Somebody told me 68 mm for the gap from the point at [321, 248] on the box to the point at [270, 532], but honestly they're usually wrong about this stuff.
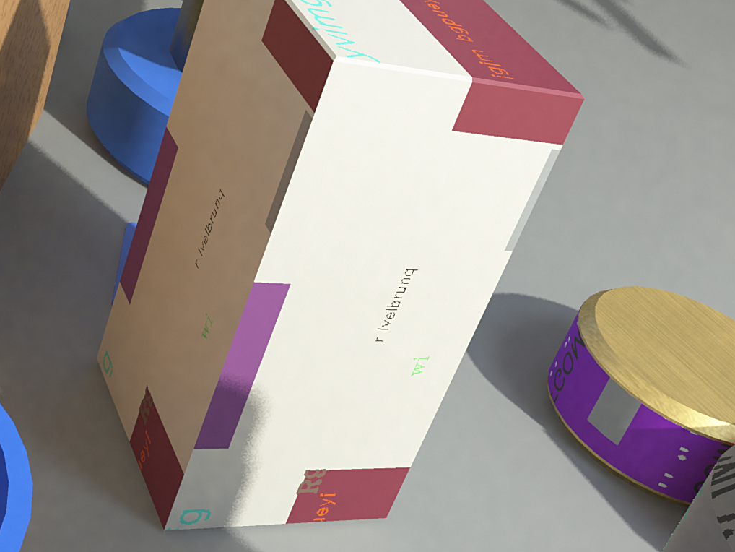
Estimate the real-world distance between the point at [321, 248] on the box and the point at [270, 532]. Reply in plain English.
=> Roughly 91 mm in a straight line.
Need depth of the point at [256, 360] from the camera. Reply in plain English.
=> Looks like 311 mm.
